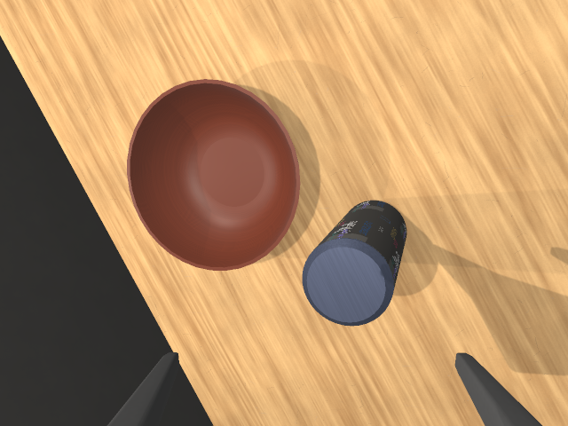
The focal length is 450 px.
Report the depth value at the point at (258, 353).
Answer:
approximately 17.3 inches
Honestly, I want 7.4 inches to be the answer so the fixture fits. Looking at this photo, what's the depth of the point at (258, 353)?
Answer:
approximately 17.3 inches
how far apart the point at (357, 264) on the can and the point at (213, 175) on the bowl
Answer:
approximately 8 inches
